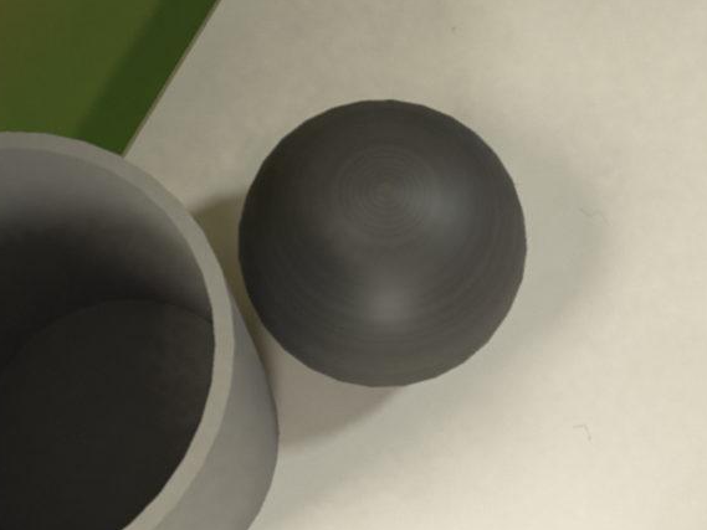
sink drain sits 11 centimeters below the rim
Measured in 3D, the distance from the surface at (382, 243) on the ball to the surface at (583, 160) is 9.8 centimeters.
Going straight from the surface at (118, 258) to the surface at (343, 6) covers 10.9 centimeters.
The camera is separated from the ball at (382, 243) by 20.5 centimeters.
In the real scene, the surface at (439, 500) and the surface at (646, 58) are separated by 13.7 centimeters, point to point.
